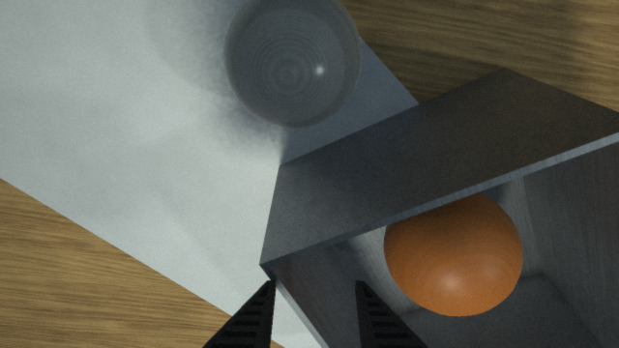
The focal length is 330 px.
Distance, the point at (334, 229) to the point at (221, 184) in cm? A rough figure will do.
roughly 10 centimeters
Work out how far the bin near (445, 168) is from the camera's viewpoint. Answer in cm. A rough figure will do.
roughly 12 centimeters
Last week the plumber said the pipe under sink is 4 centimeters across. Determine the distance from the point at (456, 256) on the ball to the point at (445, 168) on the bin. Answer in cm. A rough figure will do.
roughly 5 centimeters
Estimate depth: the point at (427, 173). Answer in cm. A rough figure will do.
roughly 12 centimeters
